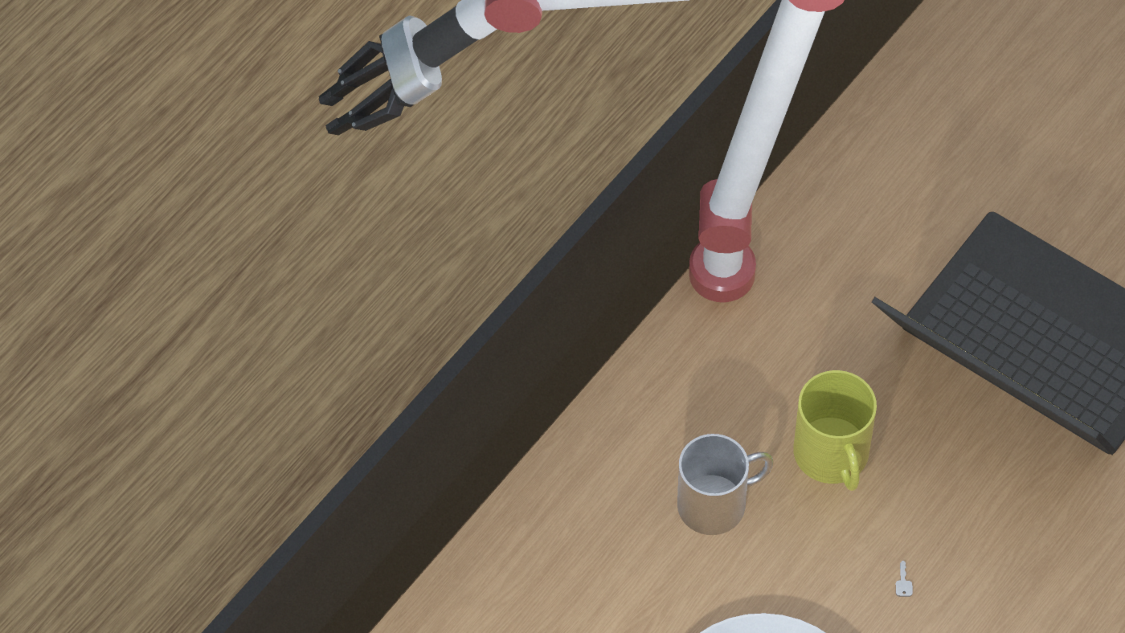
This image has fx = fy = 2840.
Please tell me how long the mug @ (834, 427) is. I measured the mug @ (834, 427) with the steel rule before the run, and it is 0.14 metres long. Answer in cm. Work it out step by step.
Physical size ≈ 14.0 cm, as given
So the length is 14.0 cm.
